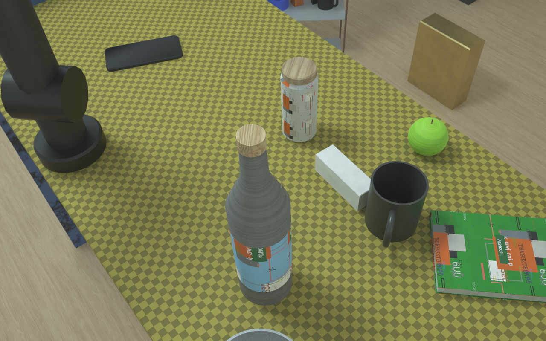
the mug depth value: 811 mm
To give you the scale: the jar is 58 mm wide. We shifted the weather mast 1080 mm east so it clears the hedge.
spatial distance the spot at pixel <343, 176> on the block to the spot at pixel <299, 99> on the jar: 140 mm
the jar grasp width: 58 mm
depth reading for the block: 806 mm
